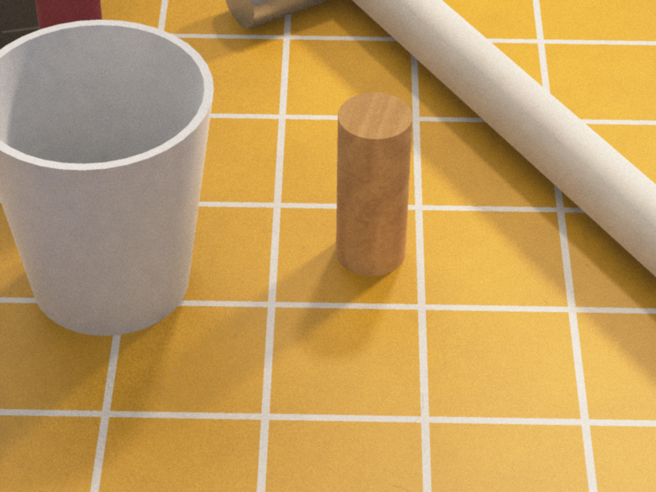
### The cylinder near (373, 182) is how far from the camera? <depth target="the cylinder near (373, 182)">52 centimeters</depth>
52 centimeters

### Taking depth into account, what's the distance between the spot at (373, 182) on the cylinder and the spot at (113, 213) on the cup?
Roughly 8 centimeters

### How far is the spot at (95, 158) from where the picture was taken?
Roughly 54.2 centimeters

